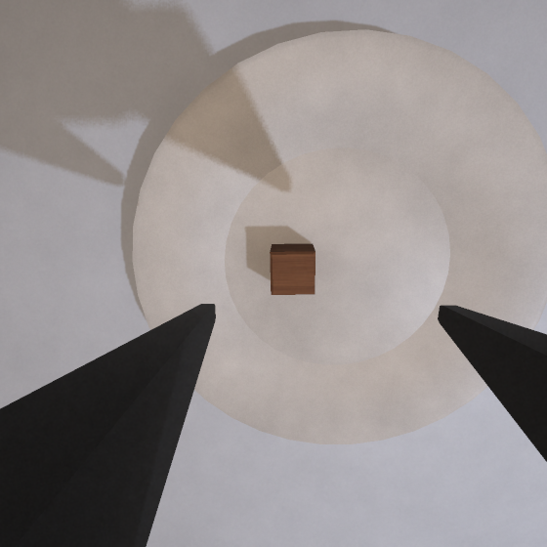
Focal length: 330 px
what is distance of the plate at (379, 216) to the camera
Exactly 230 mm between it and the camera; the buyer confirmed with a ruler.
230 mm
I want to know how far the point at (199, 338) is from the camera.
113 mm
